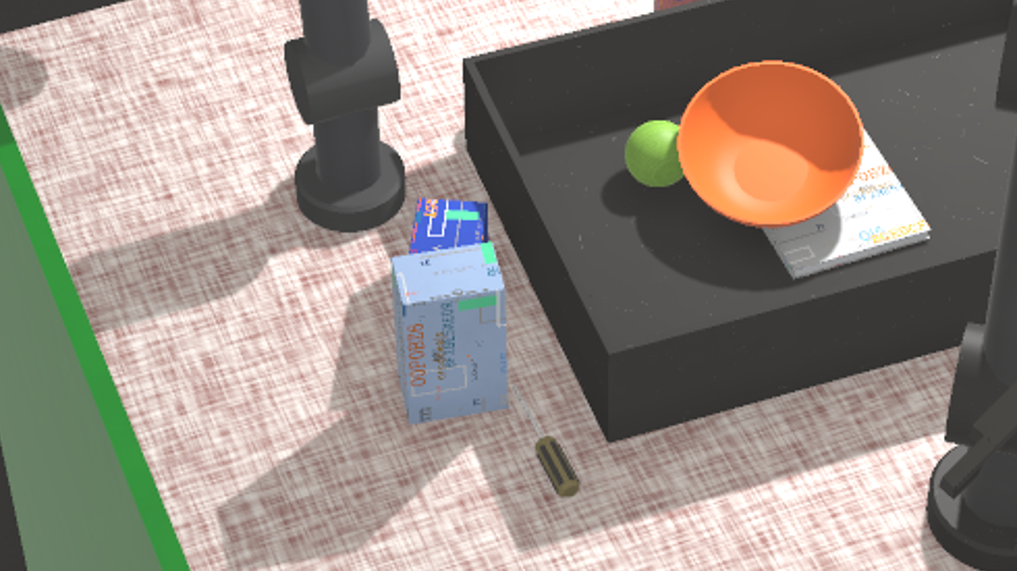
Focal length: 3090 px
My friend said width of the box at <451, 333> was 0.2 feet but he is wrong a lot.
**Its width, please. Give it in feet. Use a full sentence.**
The physical width of the box at <451, 333> comes out to 0.3 feet.

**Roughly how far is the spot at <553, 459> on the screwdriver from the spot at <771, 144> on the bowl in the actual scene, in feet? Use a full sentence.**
The 3D distance between the spot at <553, 459> on the screwdriver and the spot at <771, 144> on the bowl comes to 1.4 feet.

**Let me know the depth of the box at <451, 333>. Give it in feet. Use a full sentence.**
The distance between the lens and the box at <451, 333> is 8.9 feet.

